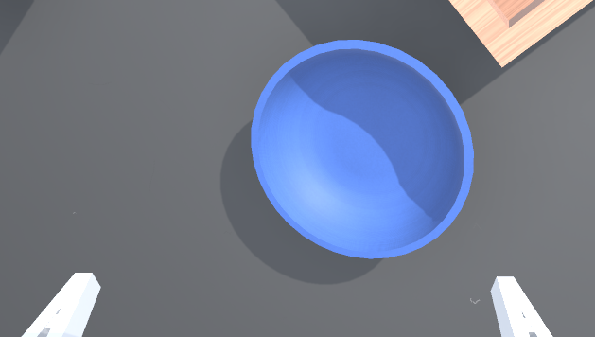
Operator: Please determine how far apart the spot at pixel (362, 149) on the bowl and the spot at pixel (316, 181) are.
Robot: about 25 mm
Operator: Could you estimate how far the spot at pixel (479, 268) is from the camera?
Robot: about 197 mm
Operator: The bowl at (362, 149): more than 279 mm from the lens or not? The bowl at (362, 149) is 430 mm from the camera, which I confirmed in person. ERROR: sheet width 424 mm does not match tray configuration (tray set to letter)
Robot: yes
